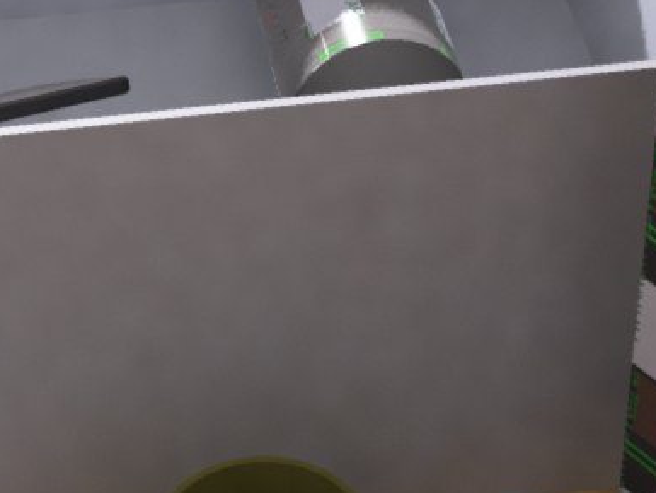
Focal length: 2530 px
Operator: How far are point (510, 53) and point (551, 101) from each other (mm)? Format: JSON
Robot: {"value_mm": 385}
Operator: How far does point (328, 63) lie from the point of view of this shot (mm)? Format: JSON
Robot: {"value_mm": 1185}
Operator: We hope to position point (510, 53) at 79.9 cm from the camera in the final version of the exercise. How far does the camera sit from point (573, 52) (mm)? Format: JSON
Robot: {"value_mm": 1330}
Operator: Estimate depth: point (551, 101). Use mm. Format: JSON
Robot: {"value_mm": 947}
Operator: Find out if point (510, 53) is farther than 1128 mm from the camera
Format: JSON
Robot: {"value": true}
